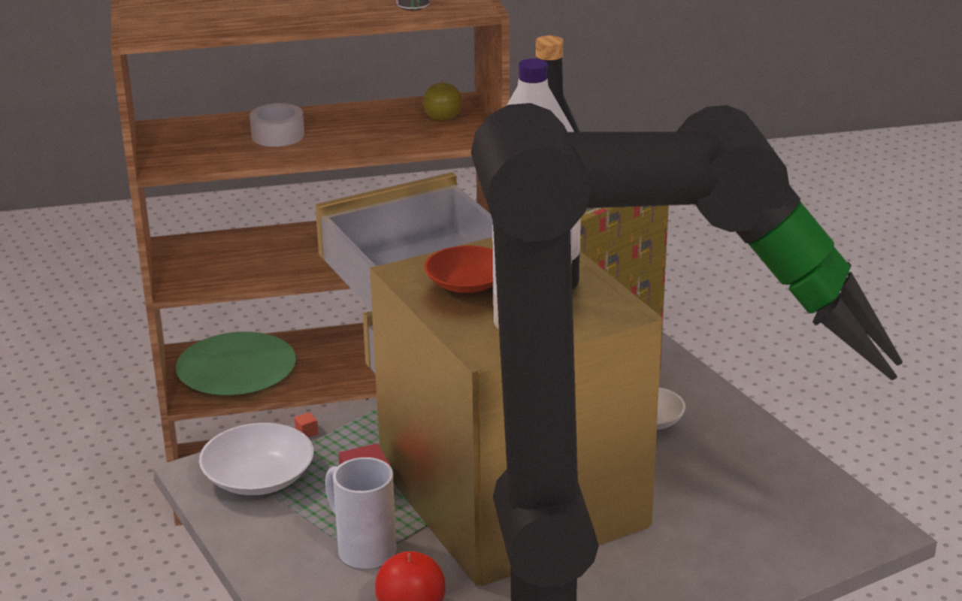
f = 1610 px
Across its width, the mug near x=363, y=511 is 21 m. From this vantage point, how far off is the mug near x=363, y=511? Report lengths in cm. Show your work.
21 m can't be right, so I'll go by the picture.
Physical size ≈ 6.9 cm
Edge pixels: (335, 514), (393, 511)
Size in the image = √((393 - 335)² + (514 - 511)²) = 58 px
Depth = focal length · physical size / size in the image = 1610 · 6.9 / 58 = 191.5 cm
